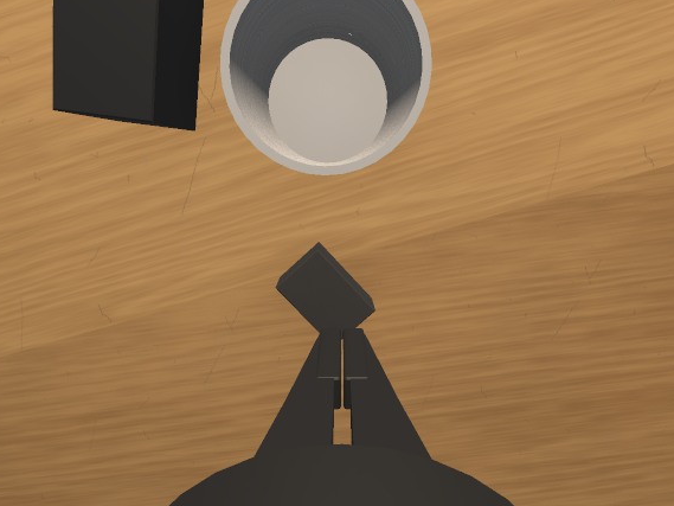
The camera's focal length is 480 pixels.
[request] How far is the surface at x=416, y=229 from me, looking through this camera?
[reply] 26.8 cm
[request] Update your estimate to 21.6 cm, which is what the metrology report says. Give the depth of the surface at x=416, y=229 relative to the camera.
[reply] 21.6 cm
